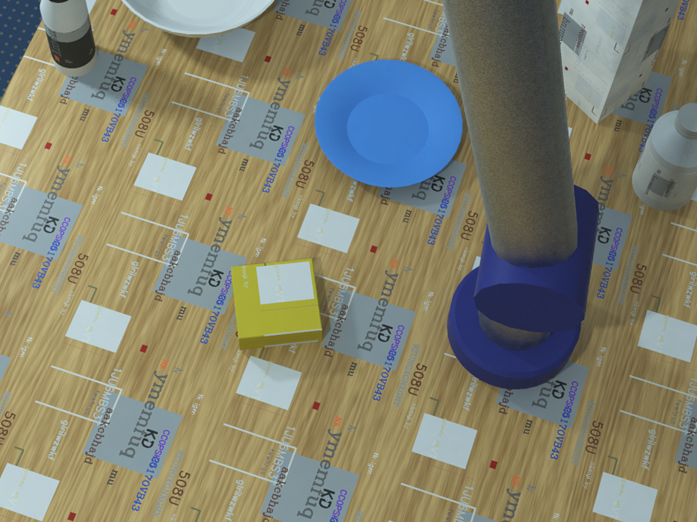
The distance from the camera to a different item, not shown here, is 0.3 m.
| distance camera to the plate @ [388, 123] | 1.4 m. |
